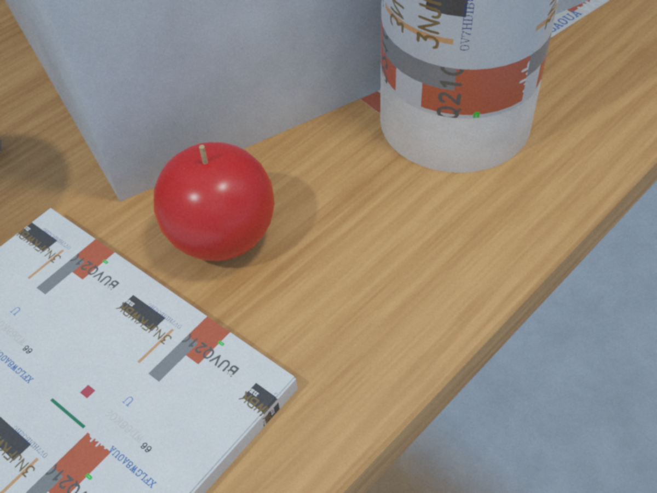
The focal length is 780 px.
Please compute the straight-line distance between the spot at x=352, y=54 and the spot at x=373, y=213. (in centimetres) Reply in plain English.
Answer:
Between the spot at x=352, y=54 and the spot at x=373, y=213, the distance is 9.8 centimetres.
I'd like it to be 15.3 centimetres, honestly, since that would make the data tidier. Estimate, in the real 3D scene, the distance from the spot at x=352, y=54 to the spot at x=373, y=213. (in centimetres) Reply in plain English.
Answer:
Straight-line distance, the spot at x=352, y=54 to the spot at x=373, y=213: 9.8 centimetres.
